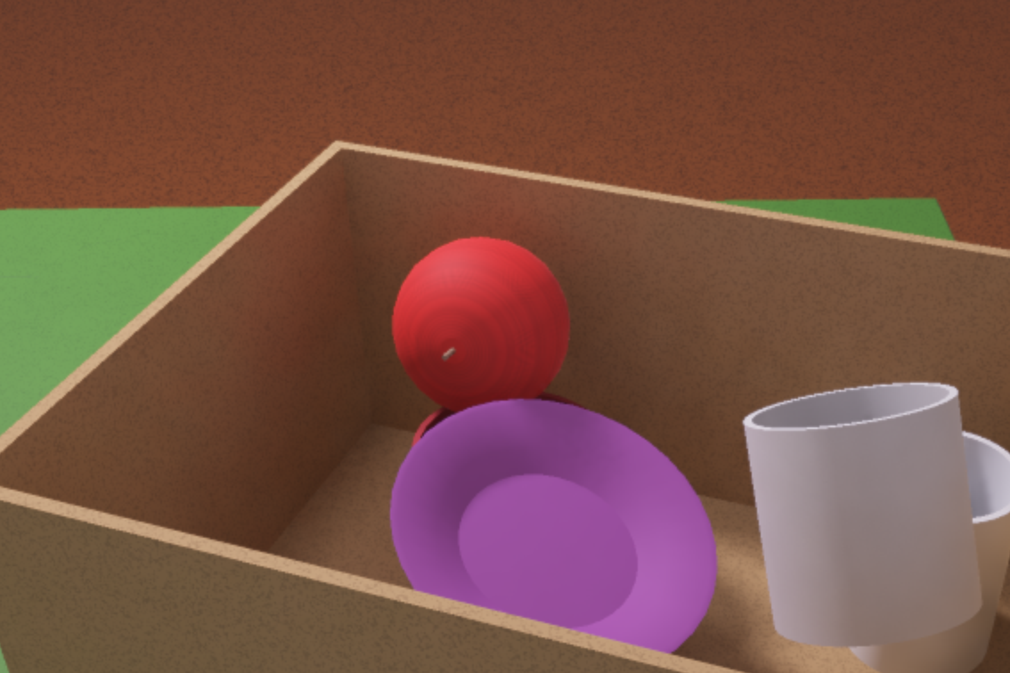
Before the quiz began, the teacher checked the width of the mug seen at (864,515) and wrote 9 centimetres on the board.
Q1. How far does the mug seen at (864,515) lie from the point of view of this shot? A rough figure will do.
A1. about 62 centimetres

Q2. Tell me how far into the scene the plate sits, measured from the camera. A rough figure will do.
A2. about 77 centimetres

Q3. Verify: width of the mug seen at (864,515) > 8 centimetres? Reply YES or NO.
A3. YES

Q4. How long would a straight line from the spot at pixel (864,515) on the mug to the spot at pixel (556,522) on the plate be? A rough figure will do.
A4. about 20 centimetres

